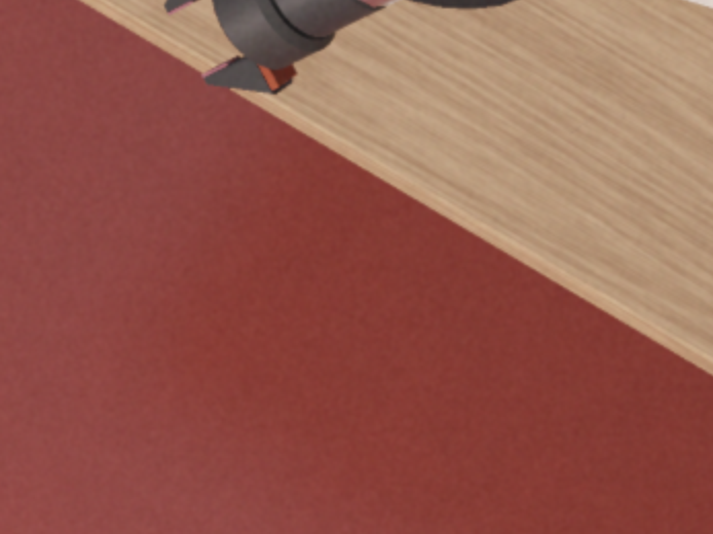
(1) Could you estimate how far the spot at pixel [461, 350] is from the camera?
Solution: Roughly 7.4 ft
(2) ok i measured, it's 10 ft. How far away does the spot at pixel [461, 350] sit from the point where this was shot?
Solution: 10 ft
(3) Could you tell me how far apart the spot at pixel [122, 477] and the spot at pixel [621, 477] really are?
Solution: Roughly 2.2 ft
